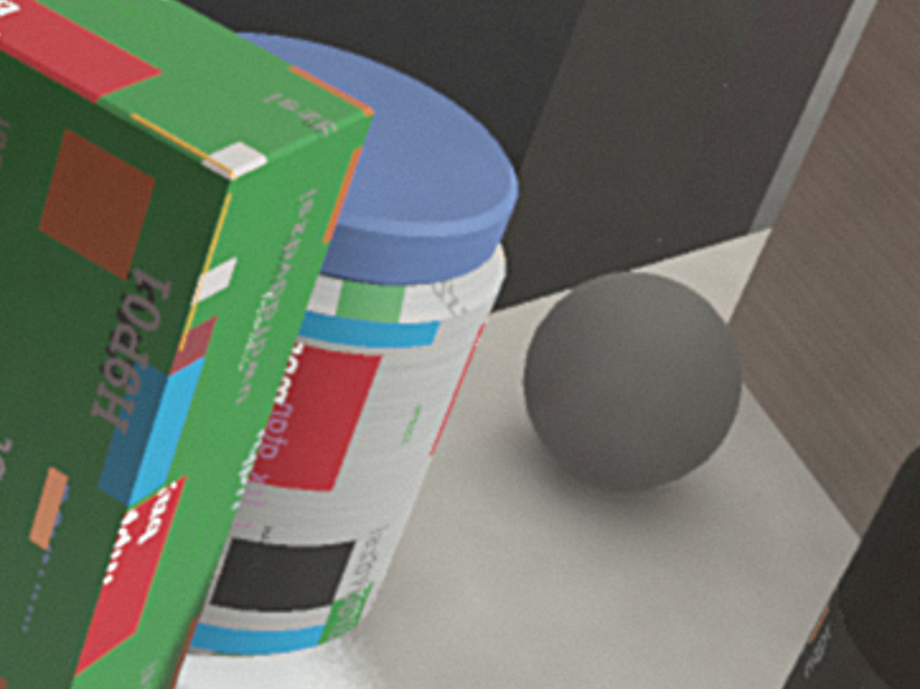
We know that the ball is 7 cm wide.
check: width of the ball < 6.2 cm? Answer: No.
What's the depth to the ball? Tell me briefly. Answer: The camera sees the ball at a depth of 72.8 cm.
